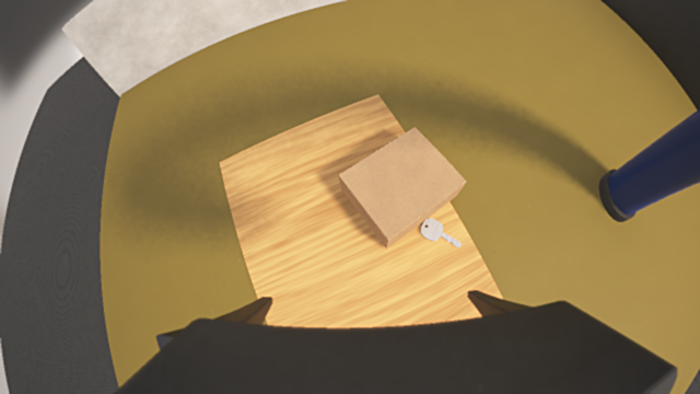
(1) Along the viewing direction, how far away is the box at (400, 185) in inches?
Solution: 12.3 inches
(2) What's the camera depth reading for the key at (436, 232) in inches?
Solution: 12.9 inches
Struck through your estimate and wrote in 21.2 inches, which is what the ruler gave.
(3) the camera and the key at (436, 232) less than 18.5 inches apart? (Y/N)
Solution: N
